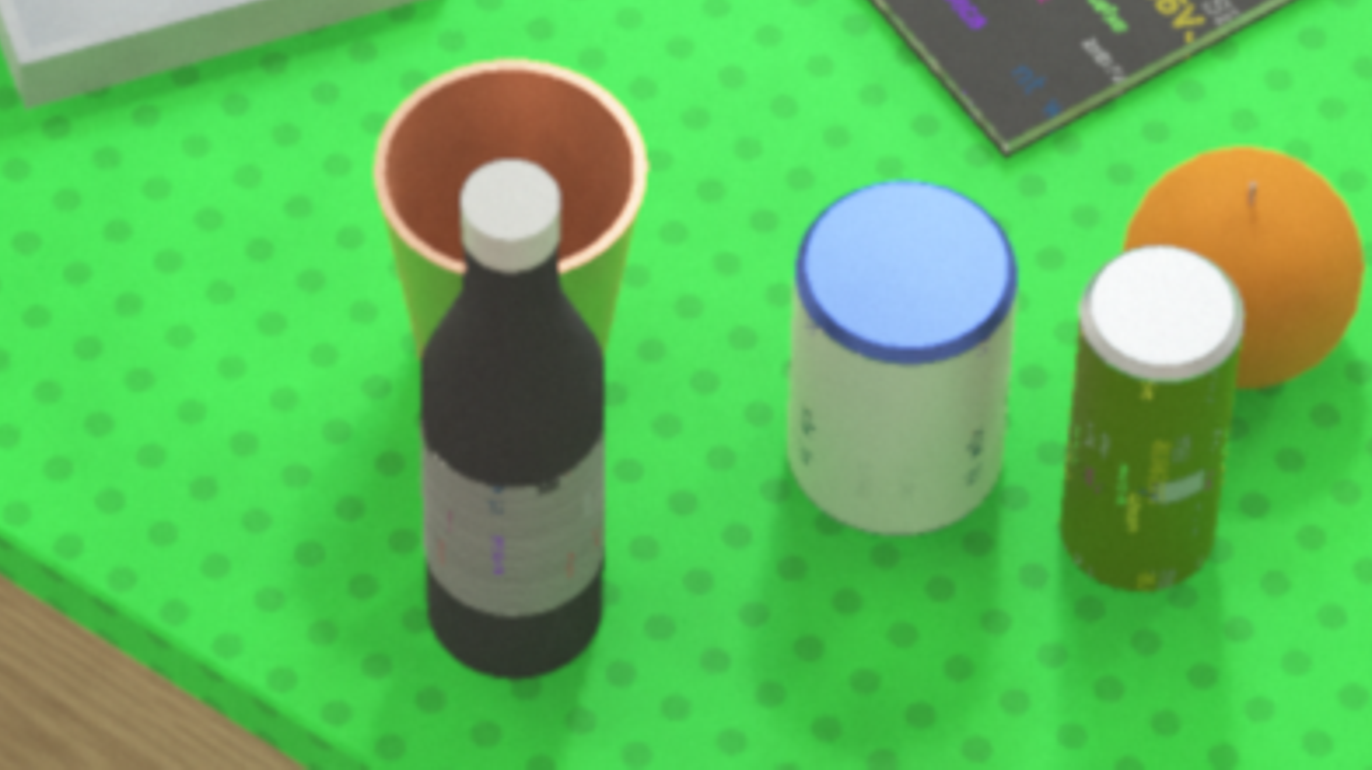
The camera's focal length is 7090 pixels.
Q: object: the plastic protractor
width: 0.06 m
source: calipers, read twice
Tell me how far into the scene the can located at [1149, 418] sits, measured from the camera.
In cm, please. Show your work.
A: Real size ≈ 5.0 cm
Edge pixels: (1073, 412), (1226, 427)
Apparent size = sqrt((1226 - 1073)^2 + (427 - 412)^2) = 154 px
Depth = focal length * real size / apparent size = 7090 * 5.0 / 154 = 230.2 cm
